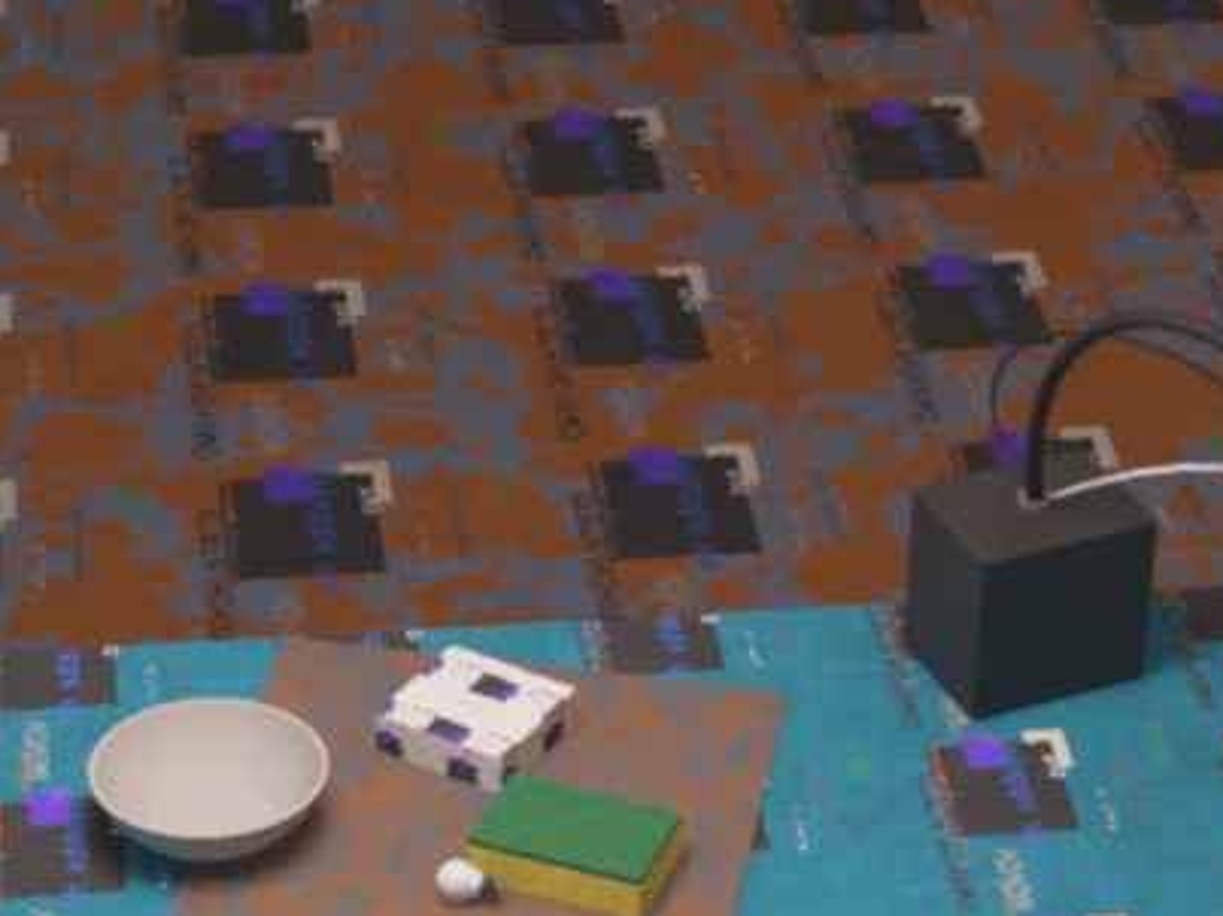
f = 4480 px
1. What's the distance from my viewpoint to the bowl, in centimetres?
259 centimeters
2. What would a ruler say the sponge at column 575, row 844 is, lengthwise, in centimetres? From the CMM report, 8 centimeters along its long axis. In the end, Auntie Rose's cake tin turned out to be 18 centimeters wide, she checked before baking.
8 centimeters
